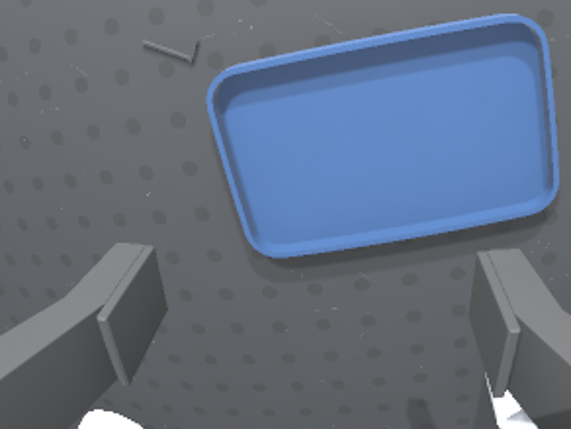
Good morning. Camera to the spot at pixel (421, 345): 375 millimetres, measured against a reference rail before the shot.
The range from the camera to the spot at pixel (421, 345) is 375 millimetres.
